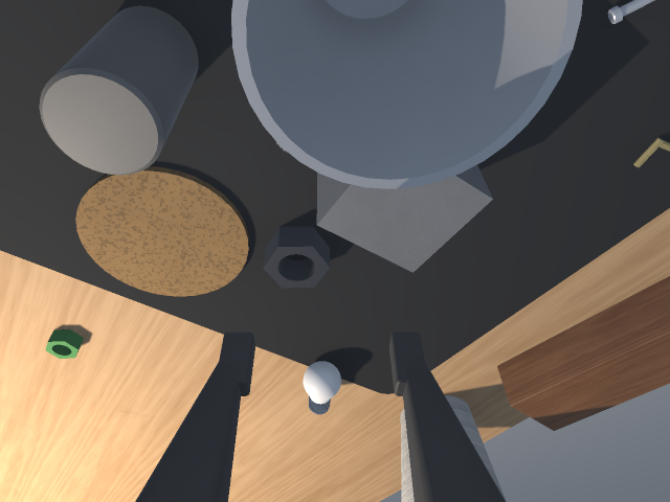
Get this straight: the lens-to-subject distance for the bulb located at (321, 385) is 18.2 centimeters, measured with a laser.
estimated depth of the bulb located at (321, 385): 18.2 centimeters
